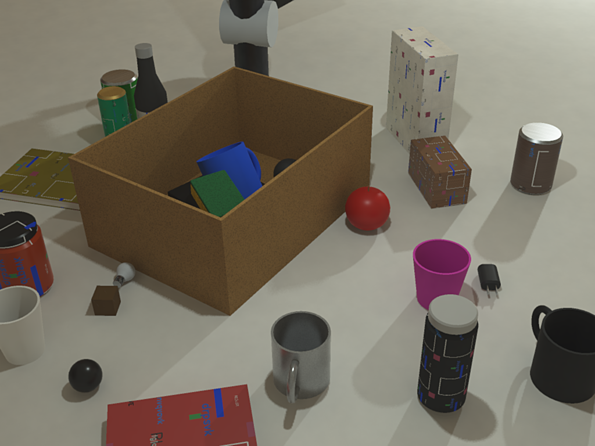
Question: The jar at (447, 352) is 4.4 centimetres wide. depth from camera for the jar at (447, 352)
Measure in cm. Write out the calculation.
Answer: Real size = 4.4 cm (given)
Edge pixels: (422, 350), (472, 356)
Size in the image = √((472 - 422)² + (356 - 350)²) = 50 px
Focal length ≈ 730 px
Depth = focal length × real size / size in the image = 730 × 4.4 / 50 = 64.2 cm
